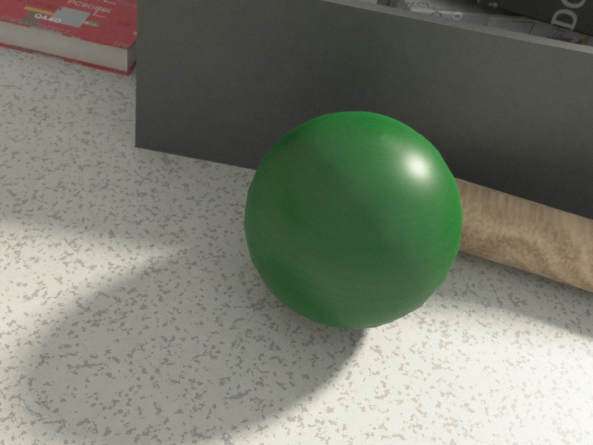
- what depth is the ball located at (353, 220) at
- Around 18.9cm.
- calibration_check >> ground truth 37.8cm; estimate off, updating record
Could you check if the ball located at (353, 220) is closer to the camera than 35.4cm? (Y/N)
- N
